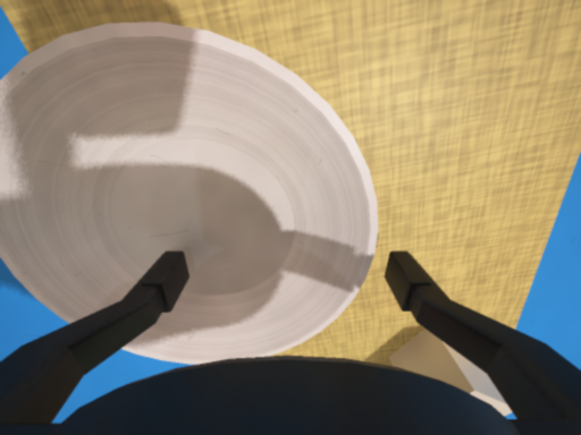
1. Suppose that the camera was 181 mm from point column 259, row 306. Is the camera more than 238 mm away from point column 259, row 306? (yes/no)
No
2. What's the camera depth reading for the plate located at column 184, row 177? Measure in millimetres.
Around 140 mm
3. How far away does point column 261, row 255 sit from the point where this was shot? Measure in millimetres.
Around 168 mm
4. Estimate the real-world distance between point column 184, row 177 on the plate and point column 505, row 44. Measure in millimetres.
Around 182 mm
